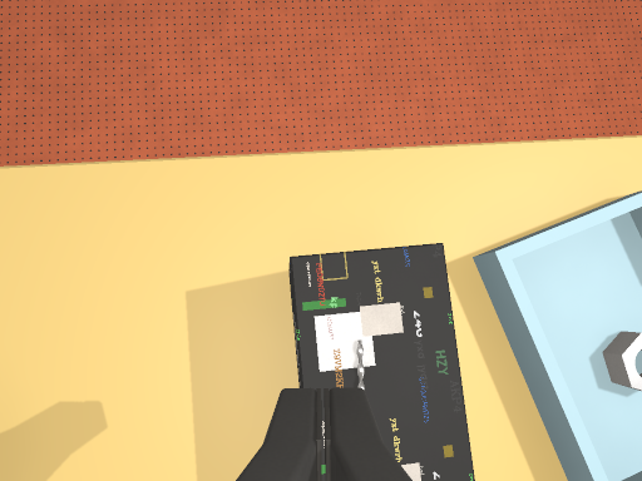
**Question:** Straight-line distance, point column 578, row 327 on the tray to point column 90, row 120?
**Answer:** 1263 mm.

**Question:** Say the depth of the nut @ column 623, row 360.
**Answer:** 267 mm.

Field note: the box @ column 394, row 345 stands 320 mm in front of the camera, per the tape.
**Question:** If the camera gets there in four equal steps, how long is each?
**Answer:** 80 mm.

